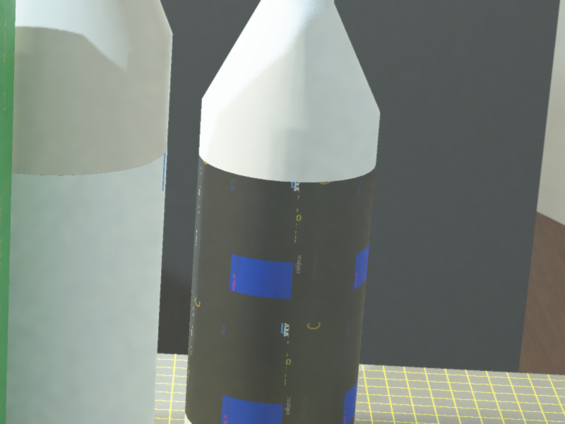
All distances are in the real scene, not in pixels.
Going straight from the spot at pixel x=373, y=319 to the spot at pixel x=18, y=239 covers 63 cm.
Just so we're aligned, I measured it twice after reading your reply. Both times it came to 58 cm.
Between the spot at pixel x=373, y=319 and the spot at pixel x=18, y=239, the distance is 58 cm.
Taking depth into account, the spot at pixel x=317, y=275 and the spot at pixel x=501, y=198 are 44 cm apart.
